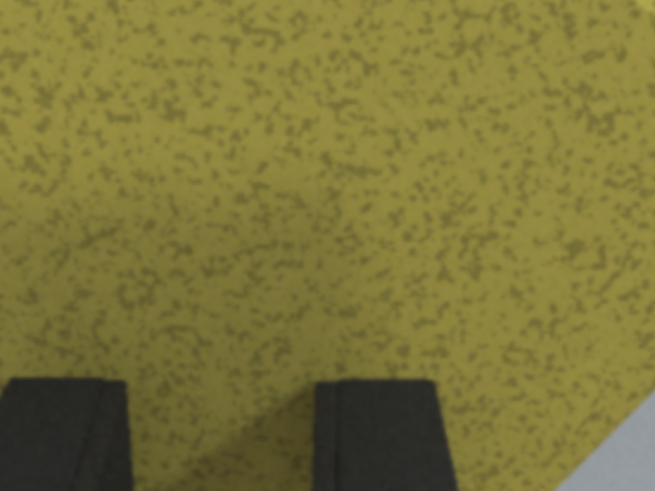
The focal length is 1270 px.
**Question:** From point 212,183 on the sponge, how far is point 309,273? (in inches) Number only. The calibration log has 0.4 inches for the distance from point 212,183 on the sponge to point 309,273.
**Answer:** 0.4

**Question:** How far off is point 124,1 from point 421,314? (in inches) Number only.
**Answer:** 1.3

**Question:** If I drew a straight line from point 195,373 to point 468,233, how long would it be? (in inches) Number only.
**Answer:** 1

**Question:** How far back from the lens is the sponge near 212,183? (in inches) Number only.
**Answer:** 3.6

